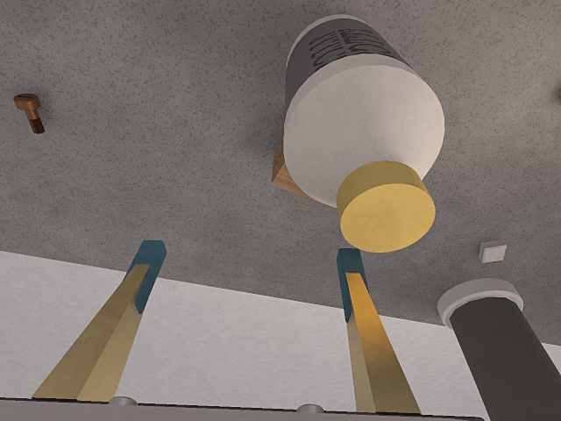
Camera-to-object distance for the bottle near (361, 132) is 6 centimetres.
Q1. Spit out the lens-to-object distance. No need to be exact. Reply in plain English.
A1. In camera coordinates, the bottle near (361, 132) has a depth of 6 centimetres.

